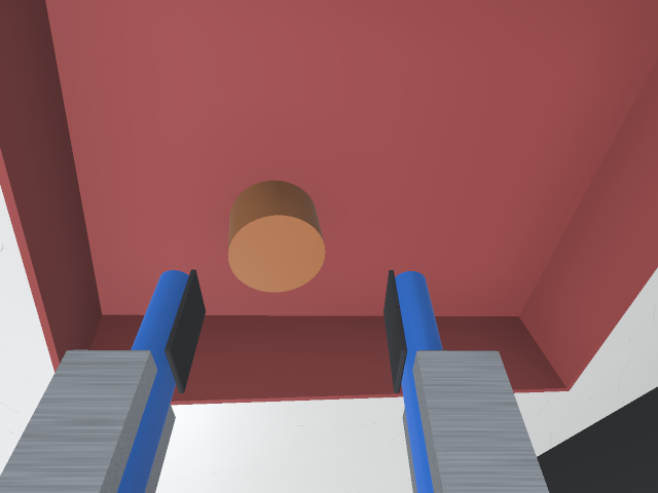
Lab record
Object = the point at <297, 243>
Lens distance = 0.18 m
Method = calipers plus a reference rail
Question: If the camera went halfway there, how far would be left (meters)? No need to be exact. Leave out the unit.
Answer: 0.09

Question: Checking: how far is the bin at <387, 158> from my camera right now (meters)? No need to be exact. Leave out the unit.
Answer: 0.19

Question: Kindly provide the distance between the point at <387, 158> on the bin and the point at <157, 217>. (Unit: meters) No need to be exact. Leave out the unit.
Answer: 0.1

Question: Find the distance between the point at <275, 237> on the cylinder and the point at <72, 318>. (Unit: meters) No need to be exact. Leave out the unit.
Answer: 0.09

